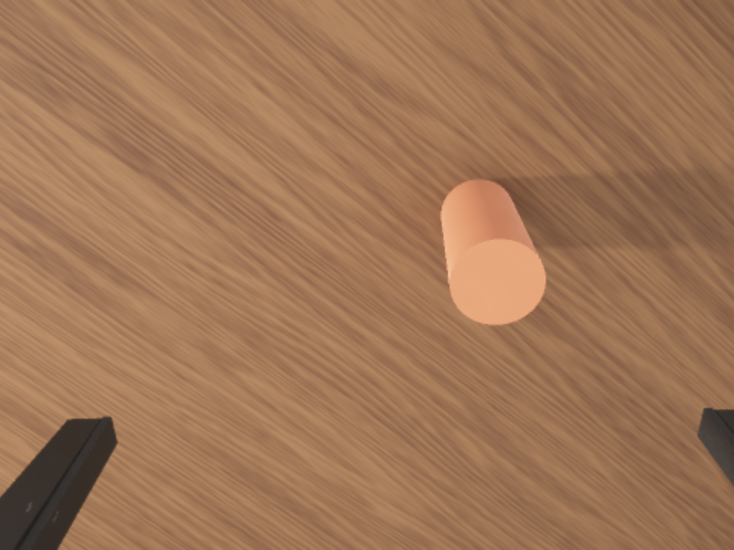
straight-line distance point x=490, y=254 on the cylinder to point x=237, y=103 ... 15 cm.
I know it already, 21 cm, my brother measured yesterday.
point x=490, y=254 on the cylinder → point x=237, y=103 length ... 21 cm.
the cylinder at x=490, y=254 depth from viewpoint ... 34 cm.
